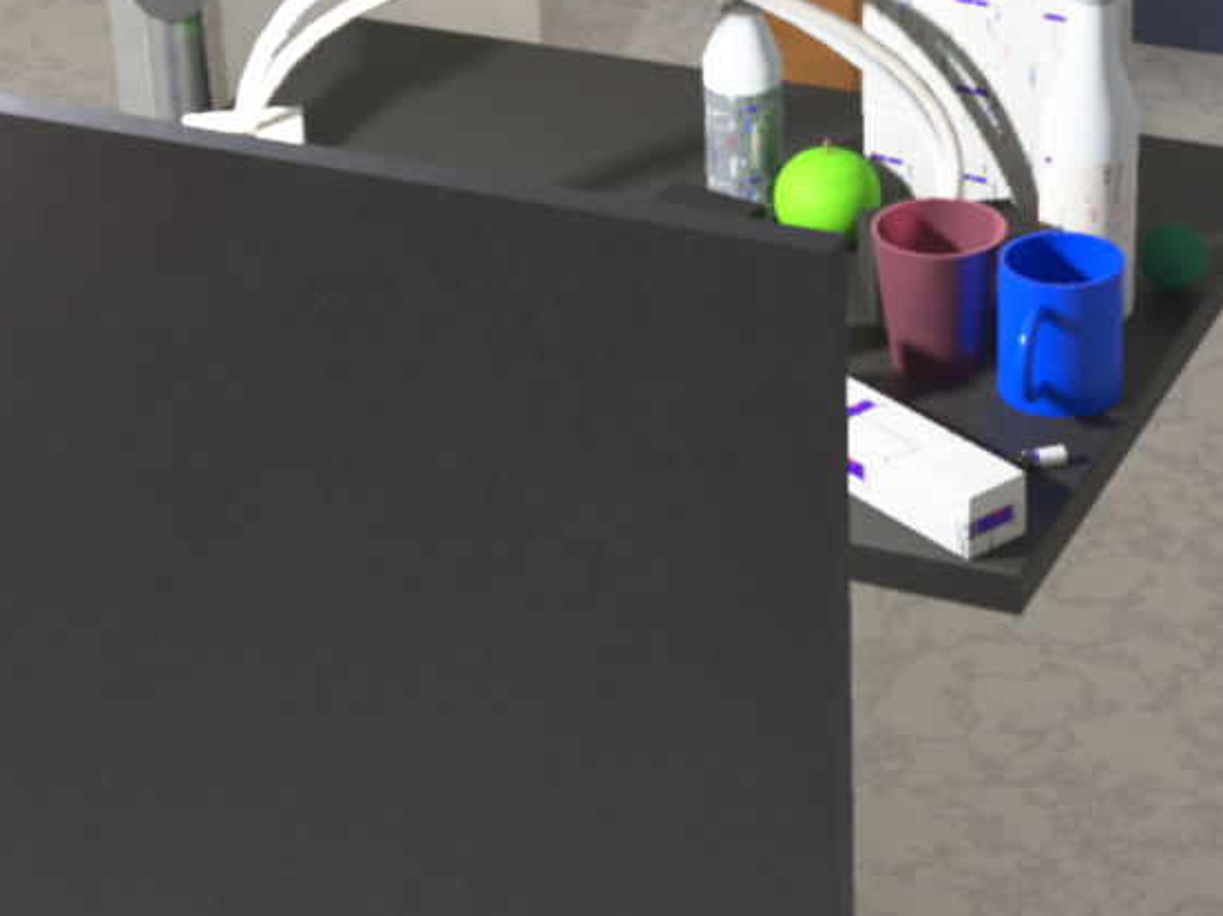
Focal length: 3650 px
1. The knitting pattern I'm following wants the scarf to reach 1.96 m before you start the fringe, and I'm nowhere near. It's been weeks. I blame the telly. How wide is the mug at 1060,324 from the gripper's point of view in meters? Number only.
0.07
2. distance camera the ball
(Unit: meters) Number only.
2.33
